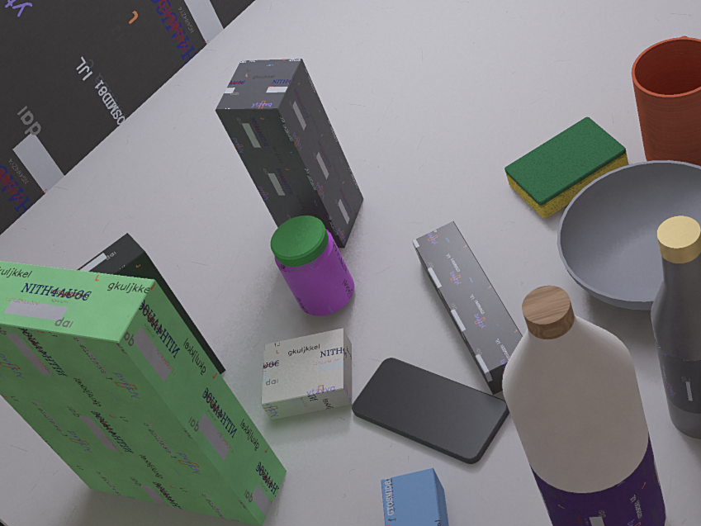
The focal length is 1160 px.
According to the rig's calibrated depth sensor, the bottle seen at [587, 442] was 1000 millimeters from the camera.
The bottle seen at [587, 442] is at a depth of 1000 millimeters.
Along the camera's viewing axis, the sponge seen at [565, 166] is 1574 millimeters out.
